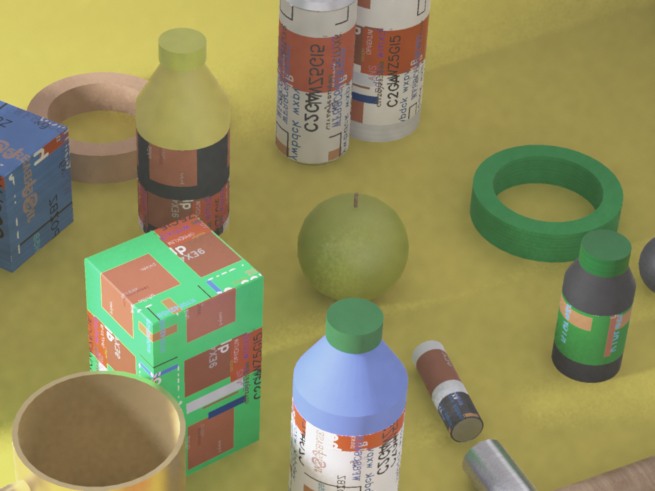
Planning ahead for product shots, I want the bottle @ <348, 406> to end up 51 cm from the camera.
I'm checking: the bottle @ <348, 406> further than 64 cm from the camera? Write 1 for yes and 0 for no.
1

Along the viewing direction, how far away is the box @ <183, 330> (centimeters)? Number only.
97

